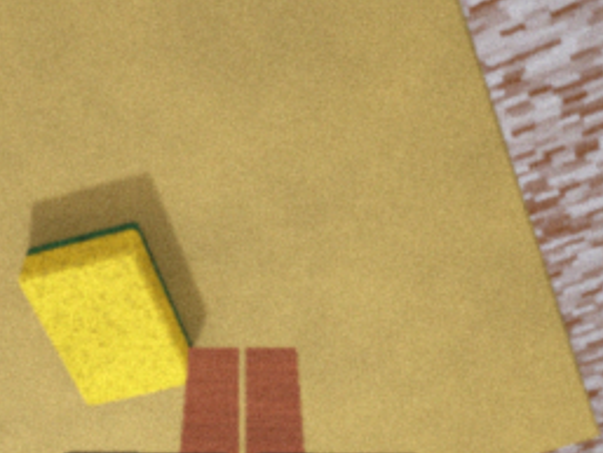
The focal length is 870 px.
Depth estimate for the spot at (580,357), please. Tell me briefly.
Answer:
172.4 centimetres from the camera.
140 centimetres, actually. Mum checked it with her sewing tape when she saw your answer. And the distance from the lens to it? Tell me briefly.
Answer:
140 centimetres.
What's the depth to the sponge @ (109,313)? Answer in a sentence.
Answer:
It's 35 centimetres away.
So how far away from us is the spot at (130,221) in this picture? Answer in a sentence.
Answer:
That's 35.1 centimetres.
